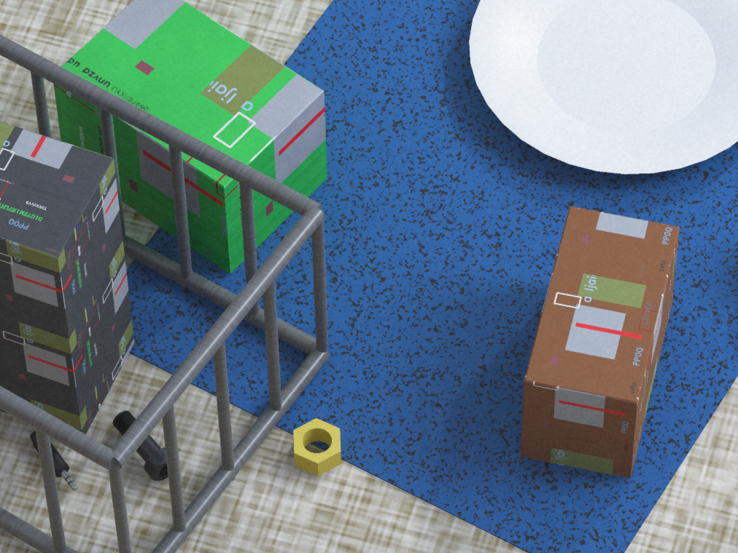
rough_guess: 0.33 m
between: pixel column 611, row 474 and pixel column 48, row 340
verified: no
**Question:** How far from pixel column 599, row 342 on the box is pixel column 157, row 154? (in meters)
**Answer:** 0.28

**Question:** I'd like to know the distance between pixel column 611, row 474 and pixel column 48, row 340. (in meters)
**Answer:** 0.32

